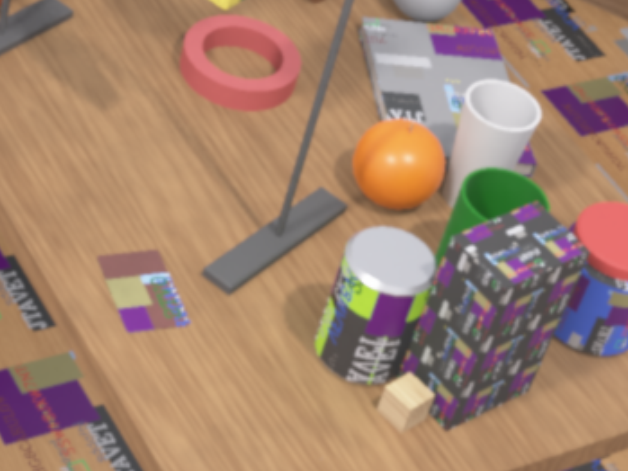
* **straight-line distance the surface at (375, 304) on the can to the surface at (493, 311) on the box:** 0.1 m
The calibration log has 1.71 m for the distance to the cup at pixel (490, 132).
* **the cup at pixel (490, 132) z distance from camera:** 1.71 m
